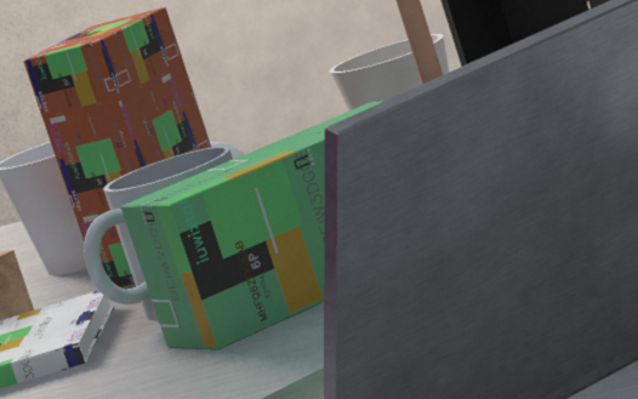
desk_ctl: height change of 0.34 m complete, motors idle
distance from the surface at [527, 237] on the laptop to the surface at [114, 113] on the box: 0.74 m
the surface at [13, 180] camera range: 2.4 m
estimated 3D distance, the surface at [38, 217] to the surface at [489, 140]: 0.94 m
